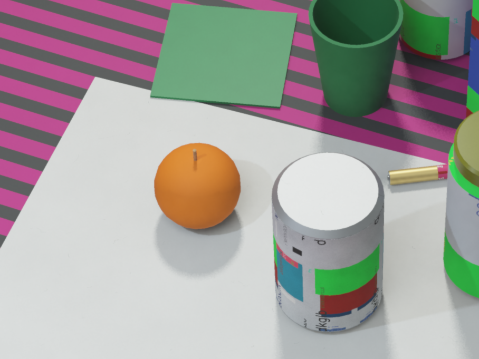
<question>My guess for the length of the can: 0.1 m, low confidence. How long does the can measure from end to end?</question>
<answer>around 0.13 m</answer>
